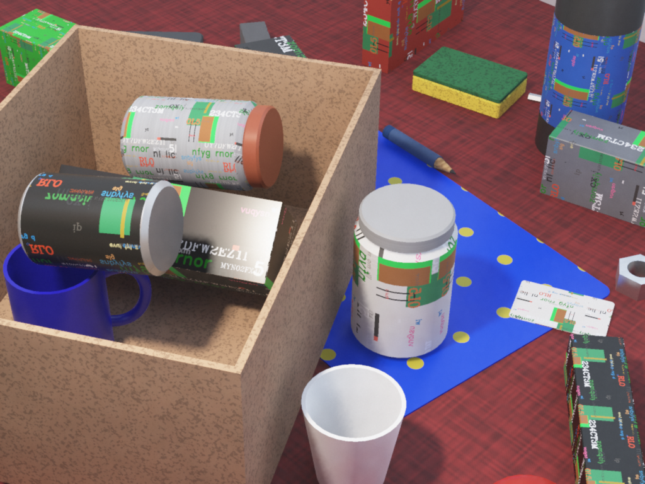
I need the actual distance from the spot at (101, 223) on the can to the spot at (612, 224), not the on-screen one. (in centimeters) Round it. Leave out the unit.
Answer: 53
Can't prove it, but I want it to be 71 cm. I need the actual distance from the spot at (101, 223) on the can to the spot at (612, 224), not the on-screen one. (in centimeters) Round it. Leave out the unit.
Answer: 53
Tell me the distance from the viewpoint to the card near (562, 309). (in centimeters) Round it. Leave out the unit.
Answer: 102
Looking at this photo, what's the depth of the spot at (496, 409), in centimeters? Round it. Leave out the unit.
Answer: 93
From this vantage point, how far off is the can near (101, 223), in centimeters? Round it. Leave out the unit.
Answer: 85
